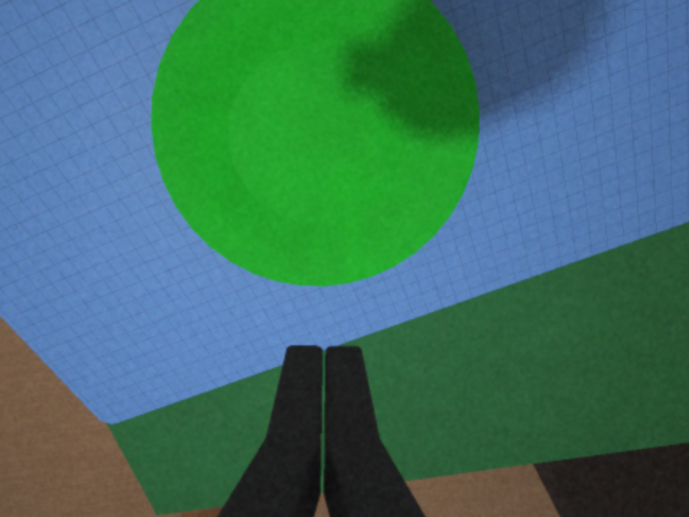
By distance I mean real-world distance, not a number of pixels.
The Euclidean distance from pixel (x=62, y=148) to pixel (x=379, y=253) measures 0.256 metres.
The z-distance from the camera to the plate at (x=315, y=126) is 0.328 metres.
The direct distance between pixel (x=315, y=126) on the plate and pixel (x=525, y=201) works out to 0.187 metres.
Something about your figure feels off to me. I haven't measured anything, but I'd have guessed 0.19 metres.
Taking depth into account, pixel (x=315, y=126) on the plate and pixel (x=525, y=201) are 0.187 metres apart.
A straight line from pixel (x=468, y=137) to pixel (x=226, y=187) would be 0.187 metres long.
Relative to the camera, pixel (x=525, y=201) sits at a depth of 0.374 metres.
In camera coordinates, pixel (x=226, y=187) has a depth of 0.34 metres.
